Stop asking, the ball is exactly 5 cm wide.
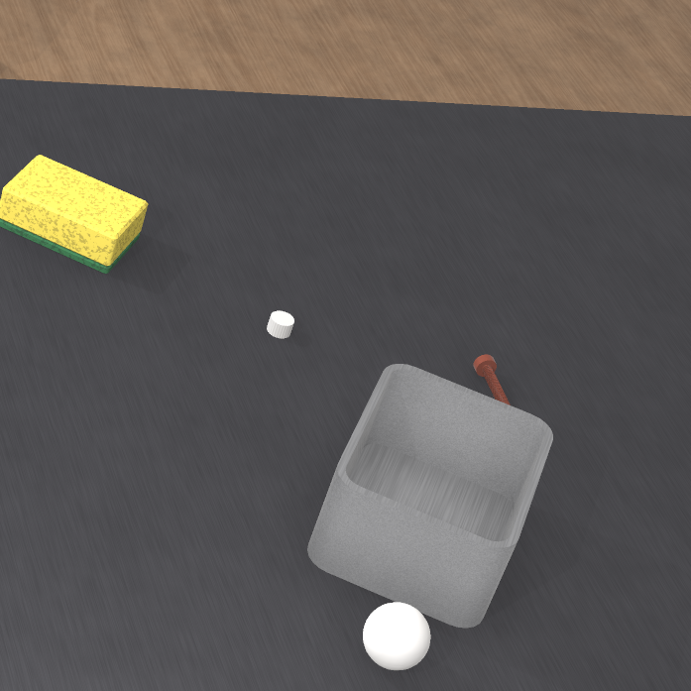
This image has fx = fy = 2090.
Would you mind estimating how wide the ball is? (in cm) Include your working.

Physical size = 5.0 cm (as stated)
There's nothing to calculate: the width is 5.0 cm.
